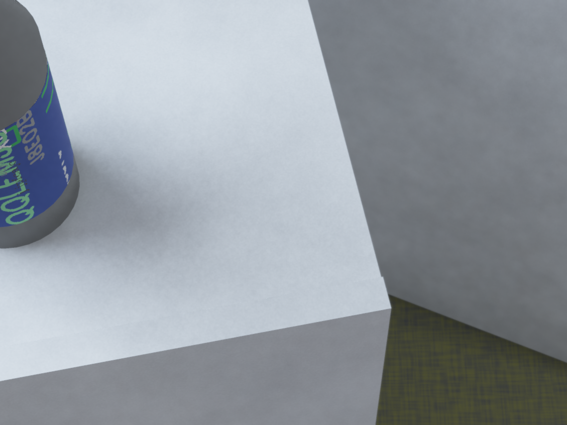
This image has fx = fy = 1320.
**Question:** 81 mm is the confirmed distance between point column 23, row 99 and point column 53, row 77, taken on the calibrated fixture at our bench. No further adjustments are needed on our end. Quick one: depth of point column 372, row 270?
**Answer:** 372 mm.

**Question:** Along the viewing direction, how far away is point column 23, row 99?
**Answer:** 327 mm.

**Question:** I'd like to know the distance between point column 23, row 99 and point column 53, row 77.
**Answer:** 81 mm.

